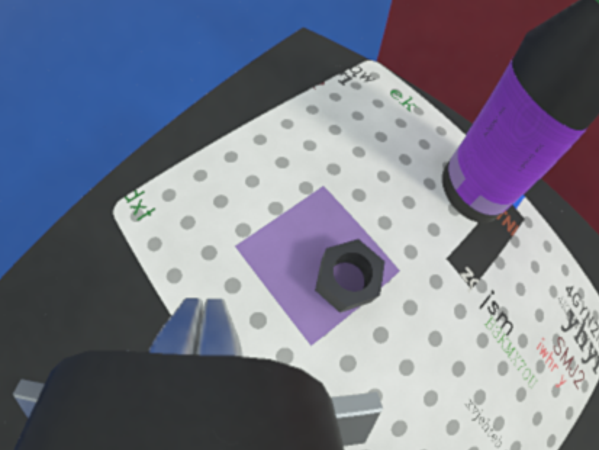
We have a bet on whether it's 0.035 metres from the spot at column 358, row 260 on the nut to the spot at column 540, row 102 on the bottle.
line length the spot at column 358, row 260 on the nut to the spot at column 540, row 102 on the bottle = 0.147 metres
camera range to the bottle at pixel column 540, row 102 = 0.152 metres
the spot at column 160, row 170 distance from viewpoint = 0.253 metres
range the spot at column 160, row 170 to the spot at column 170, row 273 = 0.086 metres
